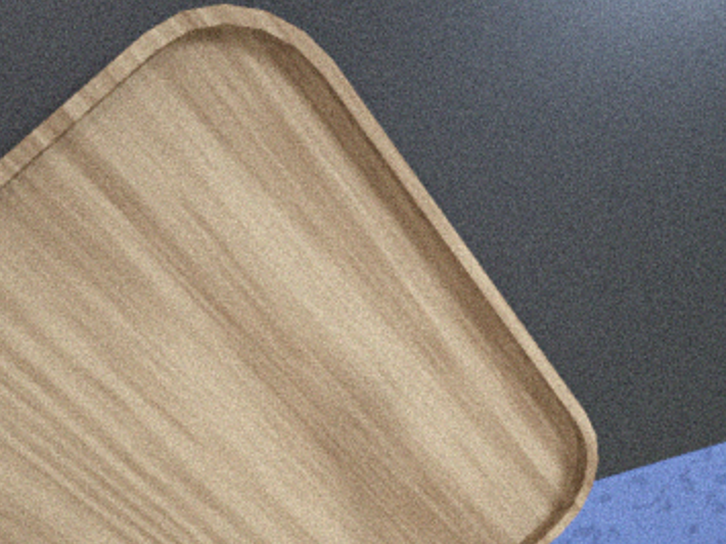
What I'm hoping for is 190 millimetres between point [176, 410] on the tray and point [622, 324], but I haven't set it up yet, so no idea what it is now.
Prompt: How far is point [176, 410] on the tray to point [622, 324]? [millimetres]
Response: 195 millimetres

